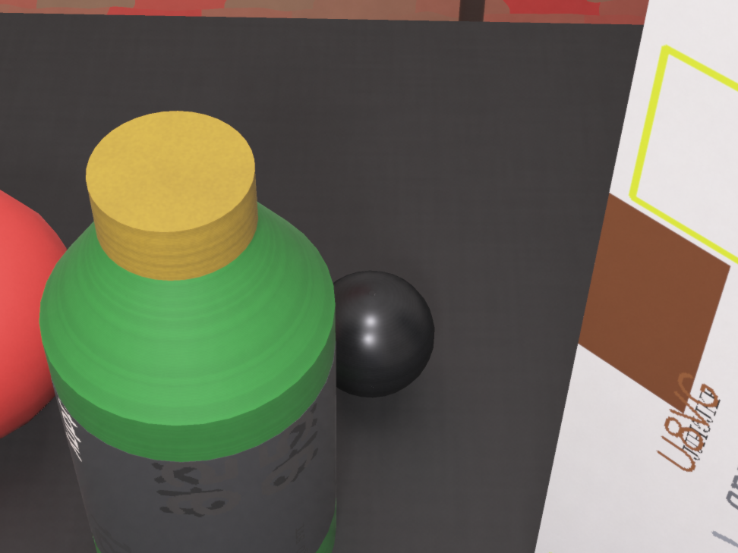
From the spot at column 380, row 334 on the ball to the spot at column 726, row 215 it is 16.5 cm.
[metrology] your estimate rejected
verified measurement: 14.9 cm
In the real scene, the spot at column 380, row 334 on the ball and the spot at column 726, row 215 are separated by 14.9 cm, point to point.
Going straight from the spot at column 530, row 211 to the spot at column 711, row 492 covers 17.2 cm.
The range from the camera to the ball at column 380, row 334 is 32.3 cm.
